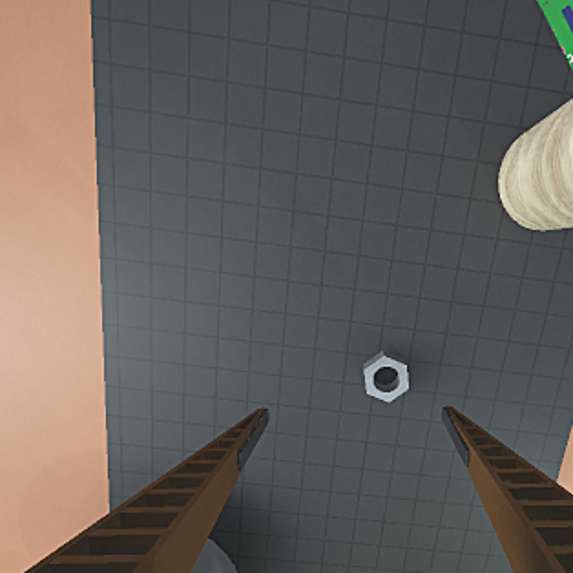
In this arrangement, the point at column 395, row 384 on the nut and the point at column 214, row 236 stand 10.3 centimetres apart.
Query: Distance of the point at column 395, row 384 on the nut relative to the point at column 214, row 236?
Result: From what you told me, 10.3 centimetres.
